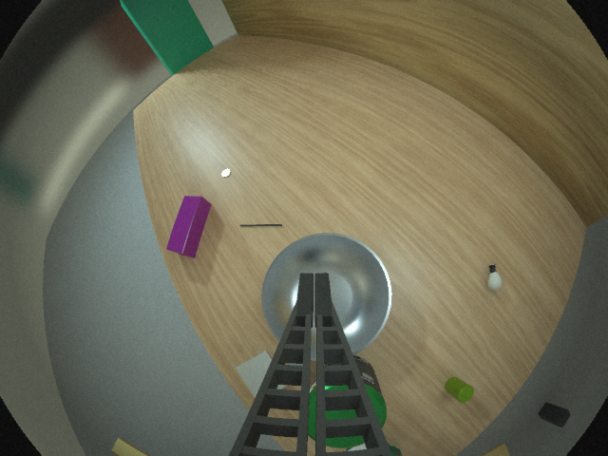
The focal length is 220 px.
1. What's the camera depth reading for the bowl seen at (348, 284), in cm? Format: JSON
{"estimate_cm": 26.8}
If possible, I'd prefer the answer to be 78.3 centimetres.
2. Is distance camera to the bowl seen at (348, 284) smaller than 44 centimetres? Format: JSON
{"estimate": true}
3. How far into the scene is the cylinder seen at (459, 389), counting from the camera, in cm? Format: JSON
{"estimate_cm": 15.3}
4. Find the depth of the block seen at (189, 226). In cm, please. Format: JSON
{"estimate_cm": 32.2}
